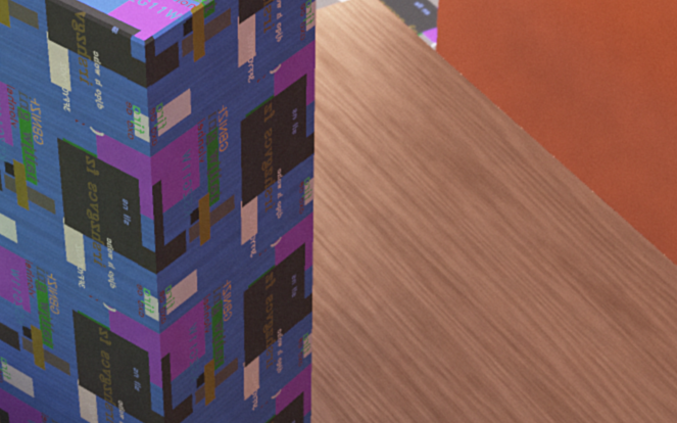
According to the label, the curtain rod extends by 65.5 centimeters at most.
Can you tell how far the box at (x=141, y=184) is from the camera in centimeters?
Approx. 54.9 cm
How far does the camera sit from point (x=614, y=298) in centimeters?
Approx. 75 cm
